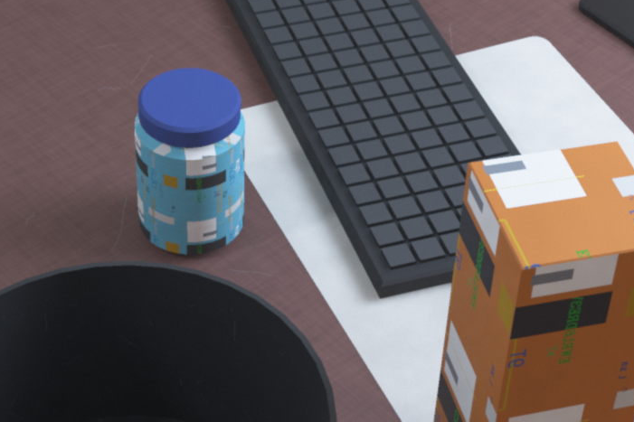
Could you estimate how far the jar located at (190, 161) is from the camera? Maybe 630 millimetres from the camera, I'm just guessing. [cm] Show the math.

True size ≈ 11.2 cm
Edges: (189, 68), (189, 254)
Size in the image = 254 - 68 = 186 px
Focal length ≈ 1600 px
Depth = focal length · true size / size in the image = 1600 · 11.2 / 186 = 96.3 cm
